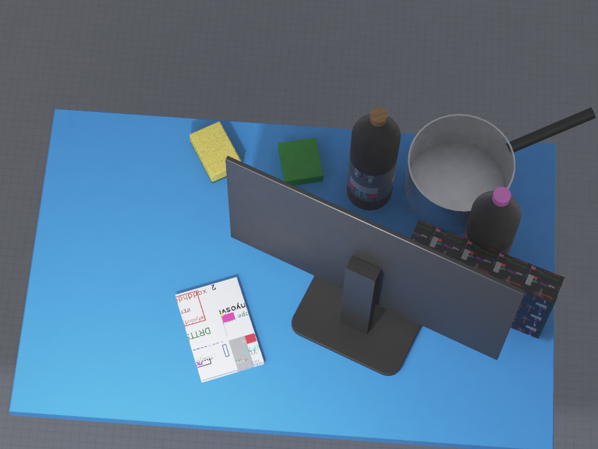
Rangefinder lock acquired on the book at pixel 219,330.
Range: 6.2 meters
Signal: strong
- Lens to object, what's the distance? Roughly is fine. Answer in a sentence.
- The camera depth at the book at pixel 219,330 is 6.2 meters.
